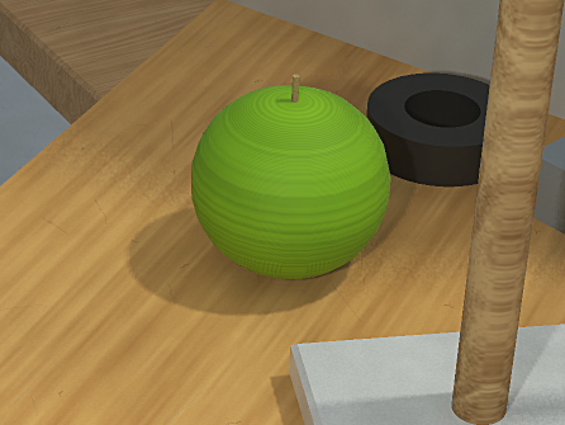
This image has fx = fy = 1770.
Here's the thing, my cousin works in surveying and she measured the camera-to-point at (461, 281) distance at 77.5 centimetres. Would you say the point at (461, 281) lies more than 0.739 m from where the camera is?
yes
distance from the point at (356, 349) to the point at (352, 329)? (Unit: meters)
0.041
